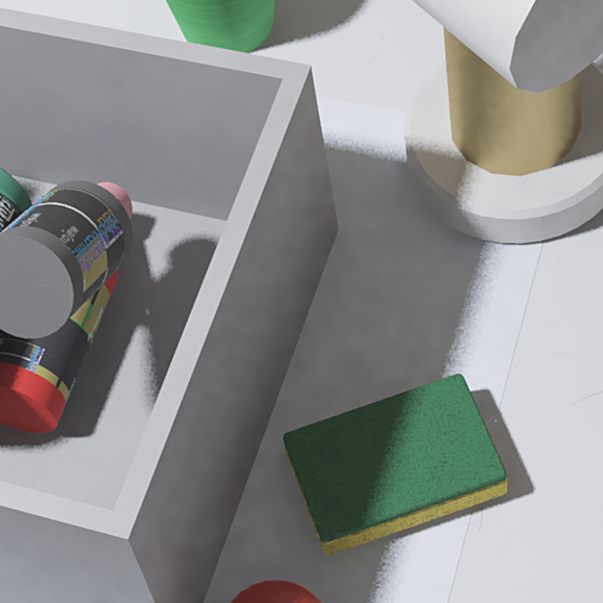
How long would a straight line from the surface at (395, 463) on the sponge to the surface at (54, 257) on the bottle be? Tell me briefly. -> My estimate is 23.4 cm.
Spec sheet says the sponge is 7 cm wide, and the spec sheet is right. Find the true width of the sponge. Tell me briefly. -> 7 cm
